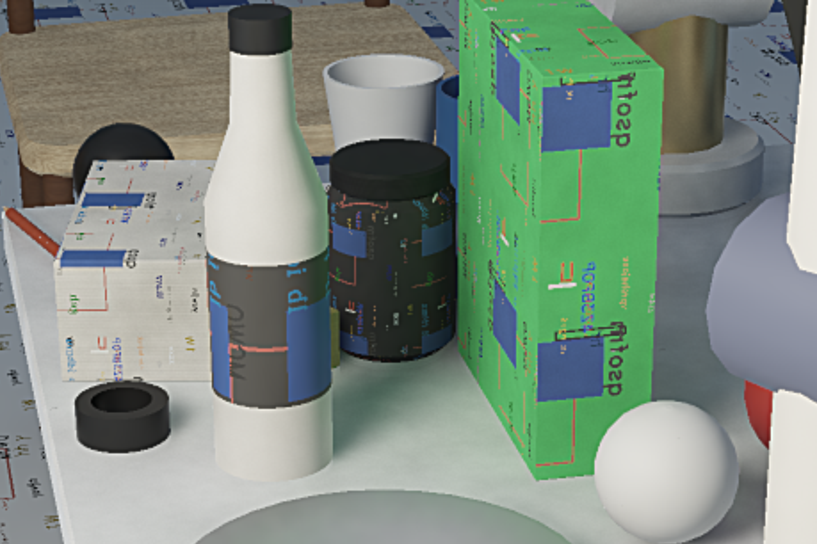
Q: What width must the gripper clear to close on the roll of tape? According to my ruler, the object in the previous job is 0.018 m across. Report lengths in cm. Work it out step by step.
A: Distance: about 124.2 cm
Edges: (75, 416), (168, 416)
Span in the image = 168 - 75 = 93 px
Focal length: about 2420 px
Actual span = distance * span in the image / focal length = 124.2 * 93 / 2420 = 4.8 cm
